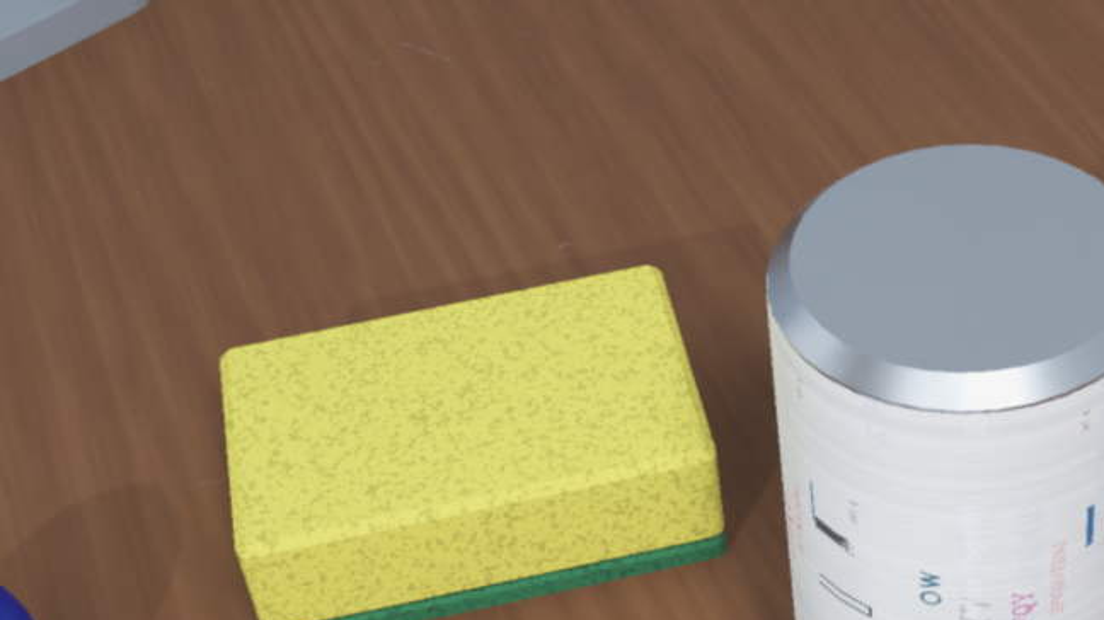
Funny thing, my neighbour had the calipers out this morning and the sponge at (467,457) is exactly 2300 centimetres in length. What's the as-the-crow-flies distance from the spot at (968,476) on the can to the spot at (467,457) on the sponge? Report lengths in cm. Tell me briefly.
Roughly 14.7 centimetres in a straight line.
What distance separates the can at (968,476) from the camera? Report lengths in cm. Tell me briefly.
Roughly 36.5 centimetres.
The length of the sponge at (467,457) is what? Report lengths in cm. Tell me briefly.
About 10 centimetres, going by the photo. Is 2300 centimetres a typo?
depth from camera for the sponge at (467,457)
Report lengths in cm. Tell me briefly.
Around 47.8 centimetres.
